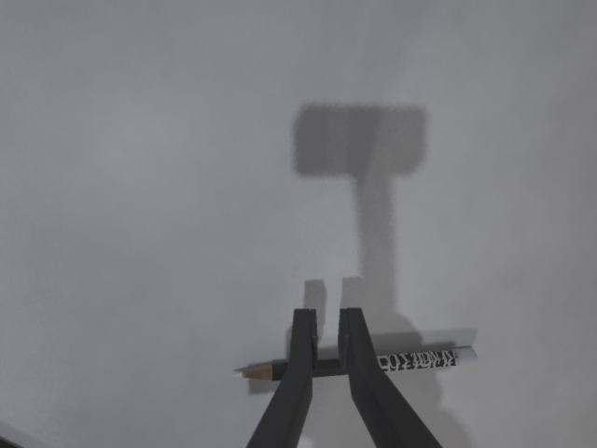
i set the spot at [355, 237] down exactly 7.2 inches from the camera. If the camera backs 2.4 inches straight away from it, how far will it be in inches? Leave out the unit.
9.6
